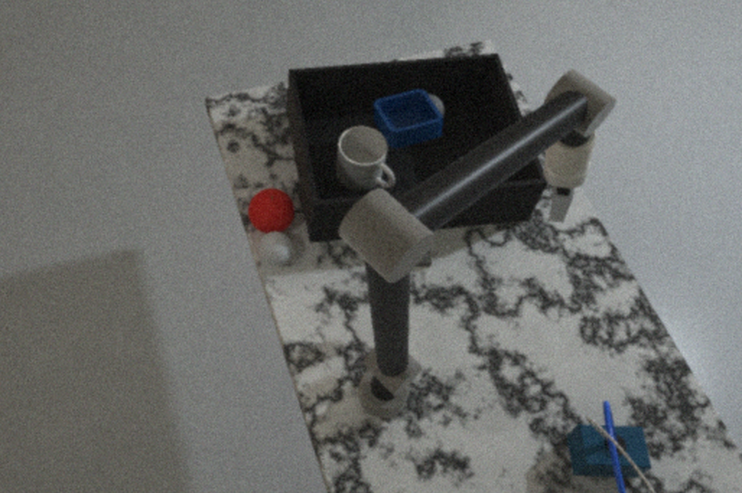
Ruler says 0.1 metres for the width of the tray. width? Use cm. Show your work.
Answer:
Actual span ≈ 10.0 cm (from the question)
No estimate is needed, so the answer is 10.0 cm.
